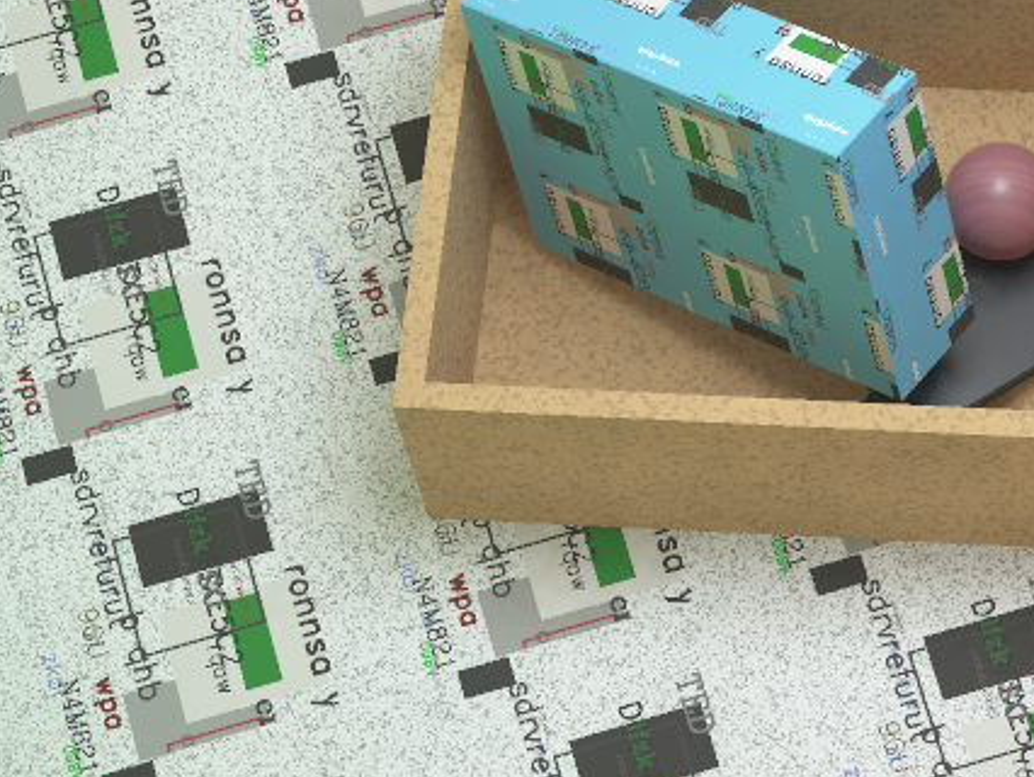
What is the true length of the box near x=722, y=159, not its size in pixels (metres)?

about 0.25 m

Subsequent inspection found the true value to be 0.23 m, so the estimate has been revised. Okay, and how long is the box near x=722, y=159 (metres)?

0.23 m

